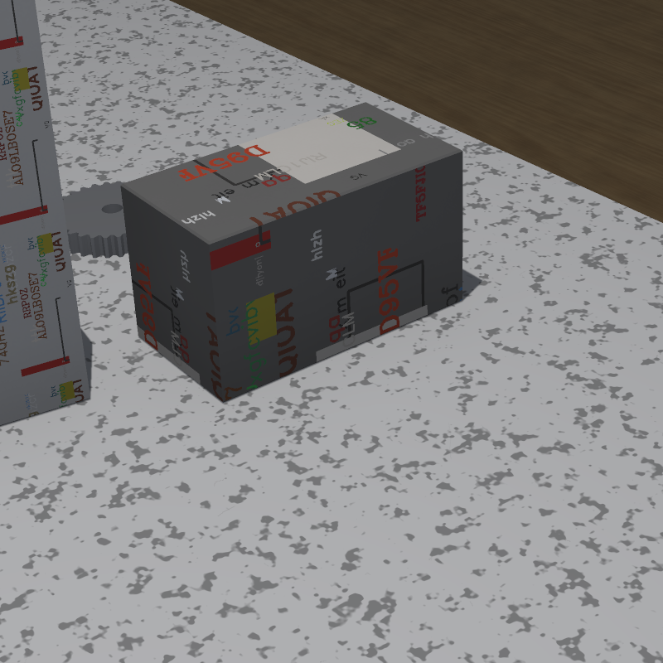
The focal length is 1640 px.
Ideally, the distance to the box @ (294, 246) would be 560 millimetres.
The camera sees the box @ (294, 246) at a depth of 600 millimetres.
